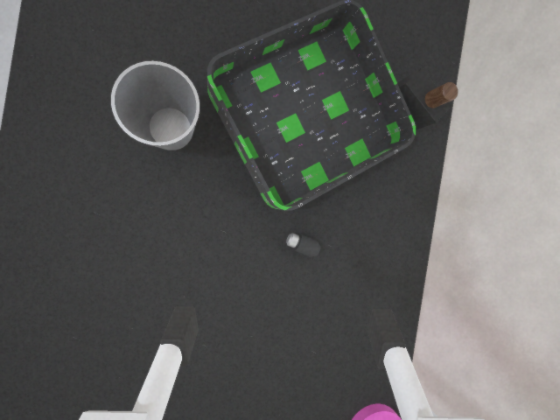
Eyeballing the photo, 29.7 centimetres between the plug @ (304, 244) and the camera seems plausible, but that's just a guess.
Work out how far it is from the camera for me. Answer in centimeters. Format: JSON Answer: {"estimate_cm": 41}
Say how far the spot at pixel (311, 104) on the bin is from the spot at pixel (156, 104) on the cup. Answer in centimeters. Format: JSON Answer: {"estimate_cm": 20.1}
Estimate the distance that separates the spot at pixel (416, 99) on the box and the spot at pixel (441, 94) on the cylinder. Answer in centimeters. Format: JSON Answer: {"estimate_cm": 3.4}
